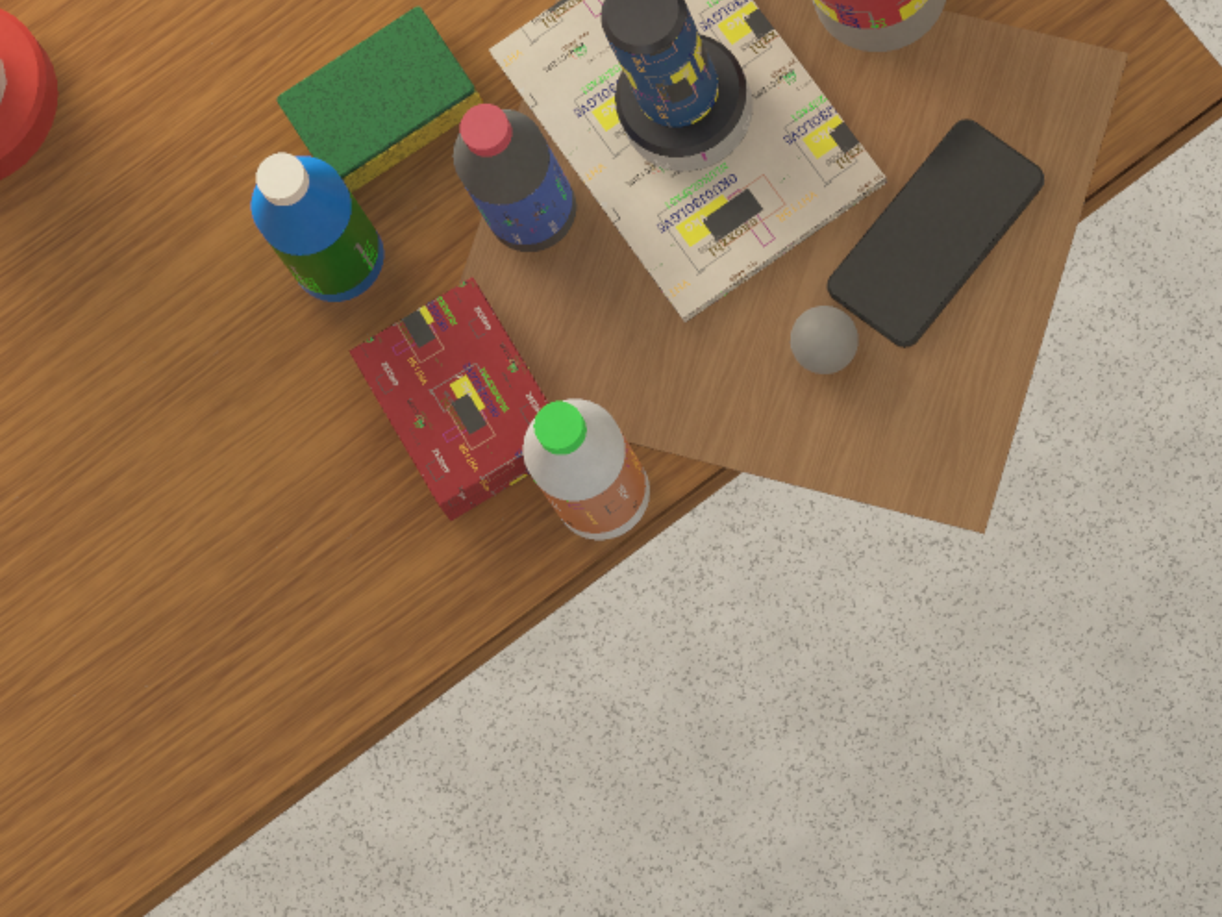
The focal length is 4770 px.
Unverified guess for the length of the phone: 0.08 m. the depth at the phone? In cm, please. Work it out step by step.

Real span ≈ 14.5 cm
Edge pixels: (863, 321), (1006, 145)
Span in the image = sqrt((1006 - 863)^2 + (321 - 145)^2) = 227 px
Depth = focal length * real span / span in the image = 4770 * 14.5 / 227 = 304.7 cm
